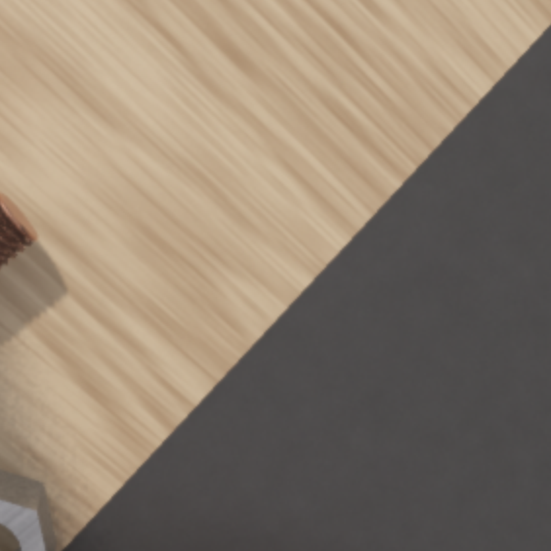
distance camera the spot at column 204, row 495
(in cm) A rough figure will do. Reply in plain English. 16 centimeters from the camera.
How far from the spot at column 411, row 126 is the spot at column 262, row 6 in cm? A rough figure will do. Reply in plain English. I'd say 4 centimeters.
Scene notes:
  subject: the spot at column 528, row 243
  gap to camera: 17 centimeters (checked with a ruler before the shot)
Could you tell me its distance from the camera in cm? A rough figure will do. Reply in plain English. No need to estimate: it's 17 centimeters.
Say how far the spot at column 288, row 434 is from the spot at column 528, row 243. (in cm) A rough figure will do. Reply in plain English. I get 7 centimeters.
